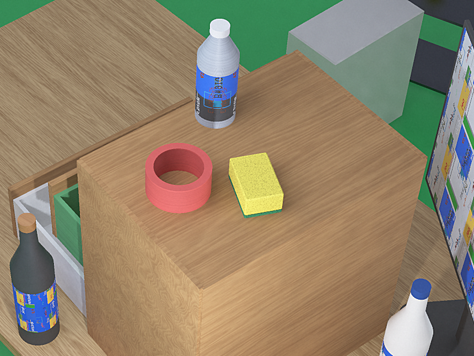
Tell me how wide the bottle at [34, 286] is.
About 0.07 m.

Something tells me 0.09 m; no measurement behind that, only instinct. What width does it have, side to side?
0.07 m

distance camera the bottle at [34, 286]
The depth is 2.08 m.

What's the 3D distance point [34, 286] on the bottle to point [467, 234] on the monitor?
My estimate is 0.74 m.

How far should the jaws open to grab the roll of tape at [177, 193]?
About 0.1 m.

